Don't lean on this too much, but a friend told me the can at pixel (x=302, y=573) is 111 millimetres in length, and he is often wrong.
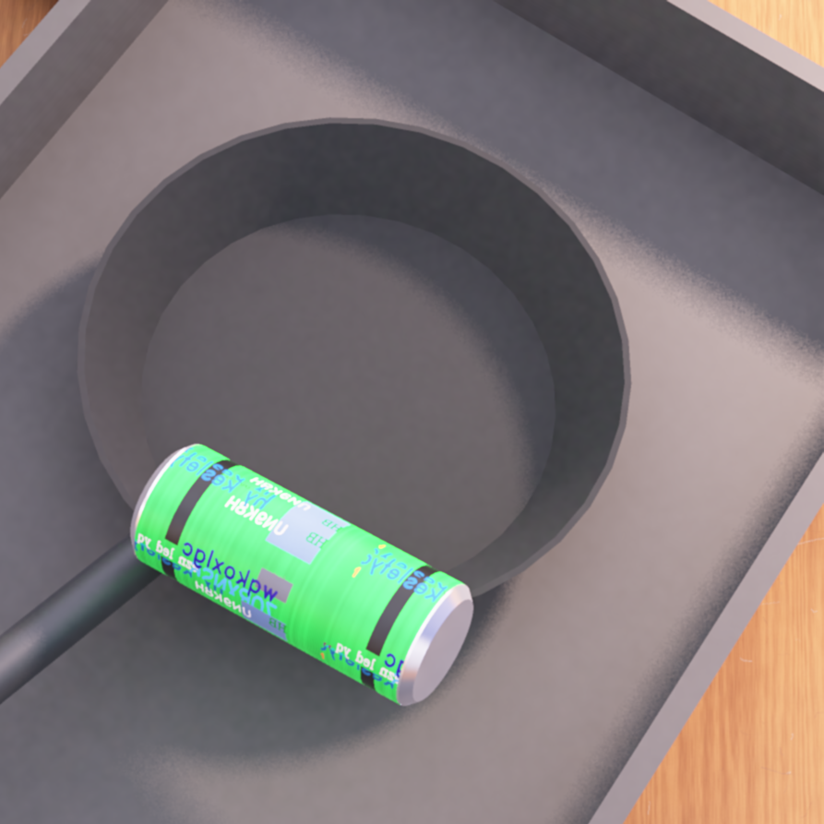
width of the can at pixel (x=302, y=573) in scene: 52 millimetres
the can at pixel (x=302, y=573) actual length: 140 millimetres
